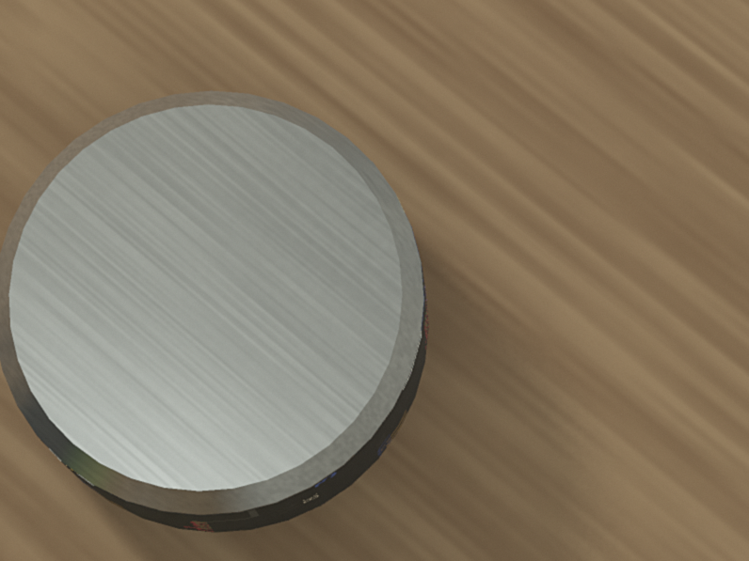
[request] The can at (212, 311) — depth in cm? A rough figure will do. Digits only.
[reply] 54
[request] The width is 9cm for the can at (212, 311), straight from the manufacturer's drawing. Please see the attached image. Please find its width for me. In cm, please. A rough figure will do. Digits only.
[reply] 9
